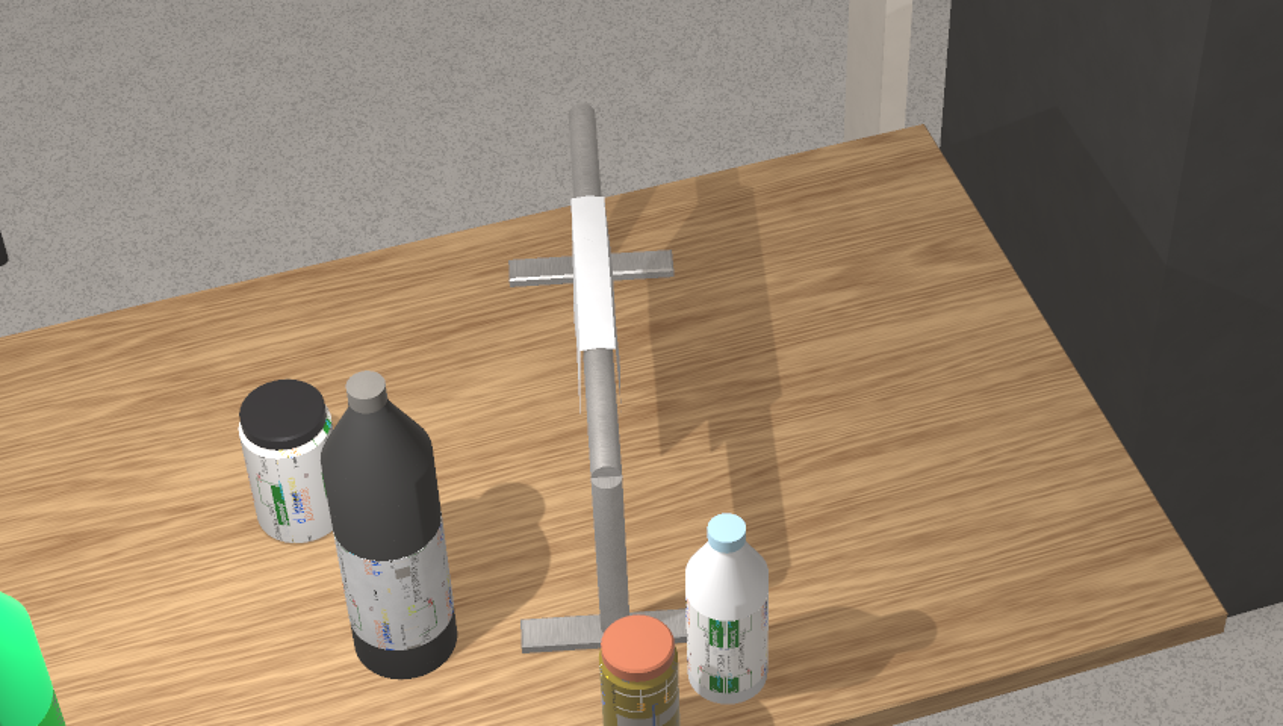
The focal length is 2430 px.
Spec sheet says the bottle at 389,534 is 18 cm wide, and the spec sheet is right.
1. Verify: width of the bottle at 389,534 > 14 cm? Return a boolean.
true
